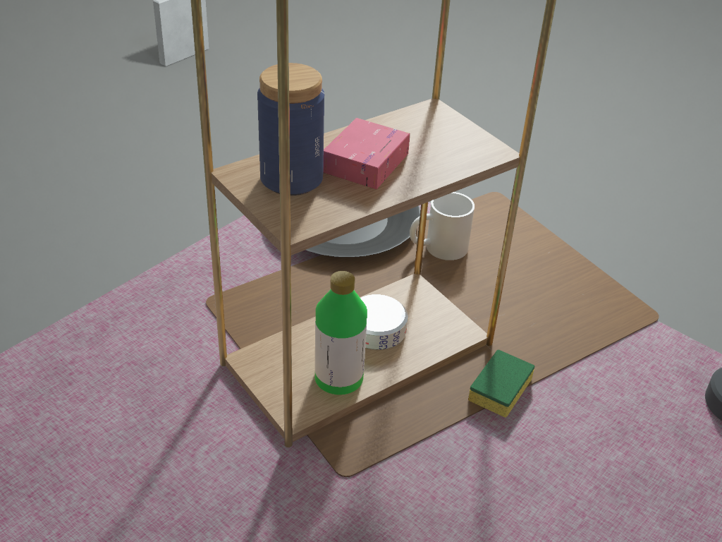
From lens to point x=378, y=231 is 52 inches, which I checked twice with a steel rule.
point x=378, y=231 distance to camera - 52 inches
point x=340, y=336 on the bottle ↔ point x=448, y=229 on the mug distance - 12.4 inches
